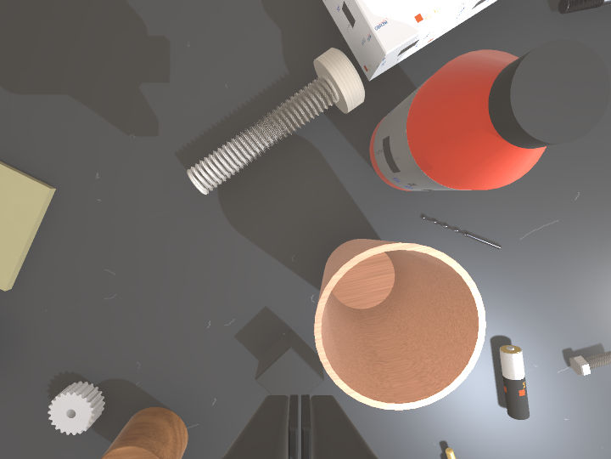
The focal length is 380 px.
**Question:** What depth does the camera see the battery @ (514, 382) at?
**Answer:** 26.4cm

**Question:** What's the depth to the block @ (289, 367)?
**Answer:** 24.1cm

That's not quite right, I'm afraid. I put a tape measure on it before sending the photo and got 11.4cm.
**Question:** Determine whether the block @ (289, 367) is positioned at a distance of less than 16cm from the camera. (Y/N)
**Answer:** Y

